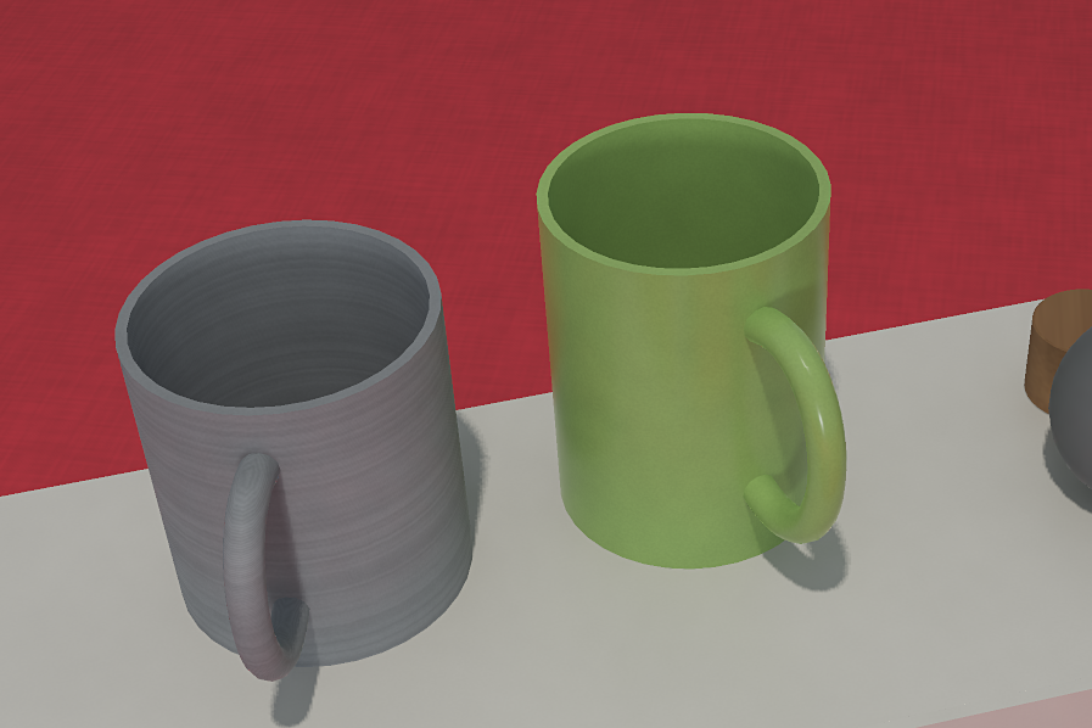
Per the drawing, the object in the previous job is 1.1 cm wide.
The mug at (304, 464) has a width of 8.1 cm.
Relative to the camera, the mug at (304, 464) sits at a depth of 47.8 cm.
